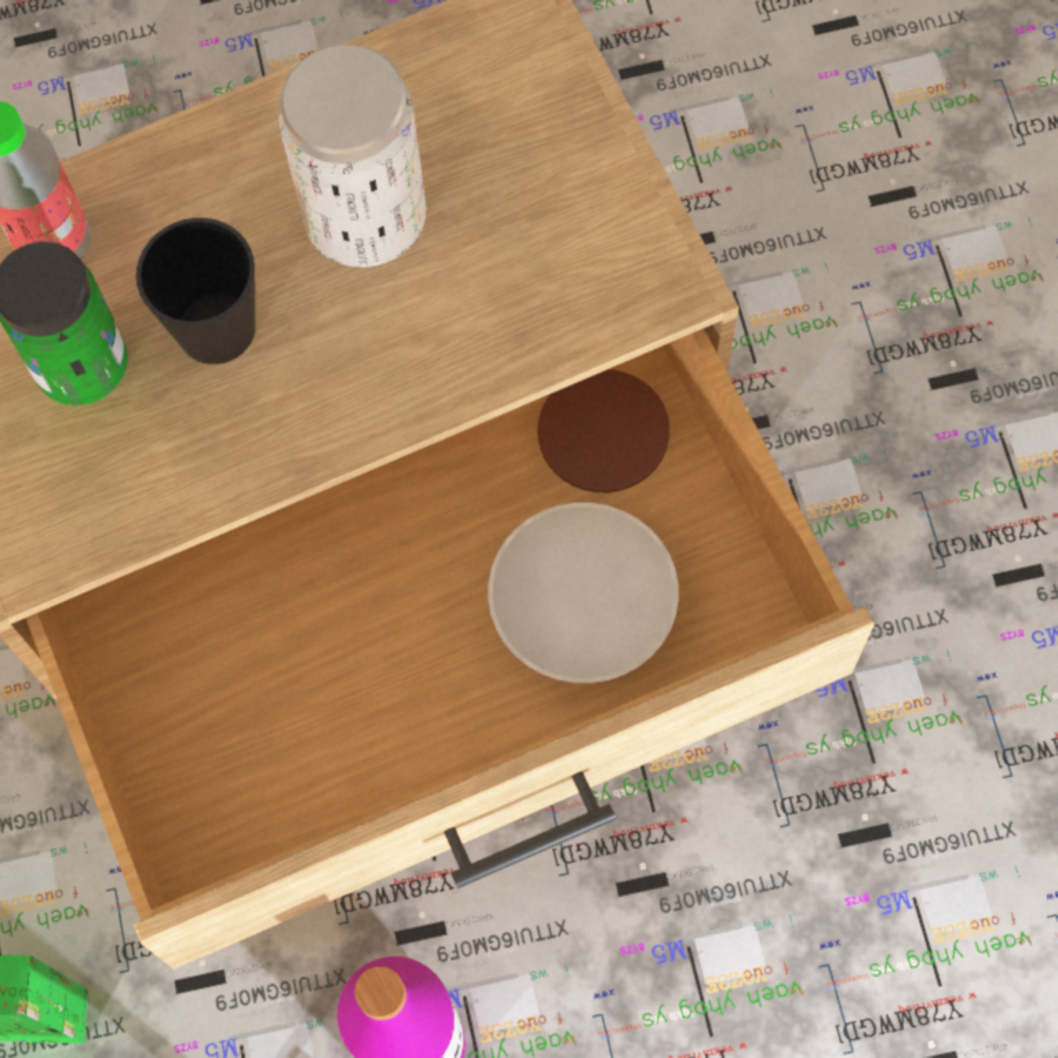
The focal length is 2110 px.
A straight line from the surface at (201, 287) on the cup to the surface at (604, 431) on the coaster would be 1 foot long.
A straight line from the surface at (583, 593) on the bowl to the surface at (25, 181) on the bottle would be 1.5 feet long.
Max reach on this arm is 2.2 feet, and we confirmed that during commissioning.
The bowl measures 0.4 feet across.
